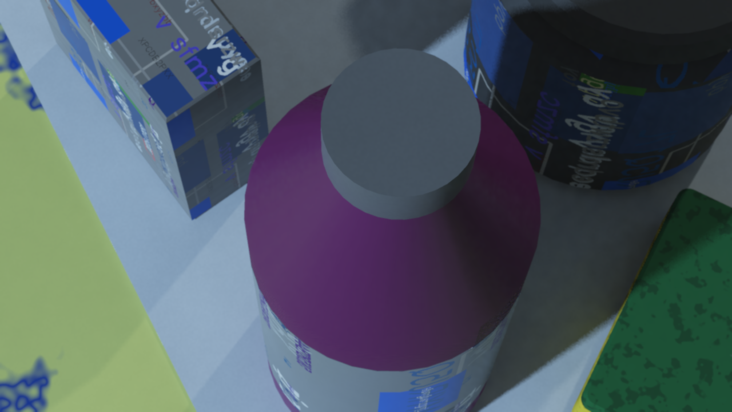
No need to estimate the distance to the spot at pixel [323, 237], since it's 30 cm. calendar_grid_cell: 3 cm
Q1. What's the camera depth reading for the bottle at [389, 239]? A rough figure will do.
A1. 29 cm

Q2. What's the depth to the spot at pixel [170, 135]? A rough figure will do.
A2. 37 cm

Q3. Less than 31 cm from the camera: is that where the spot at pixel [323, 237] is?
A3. yep

